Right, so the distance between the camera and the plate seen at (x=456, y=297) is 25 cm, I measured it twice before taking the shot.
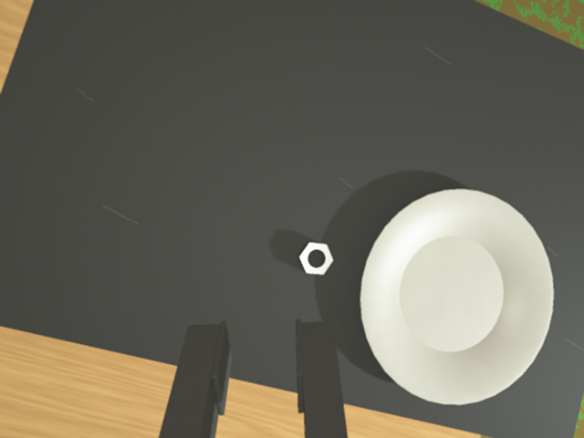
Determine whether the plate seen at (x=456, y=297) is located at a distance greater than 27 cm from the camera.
No

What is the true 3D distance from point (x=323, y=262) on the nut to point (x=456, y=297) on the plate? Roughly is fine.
9 cm

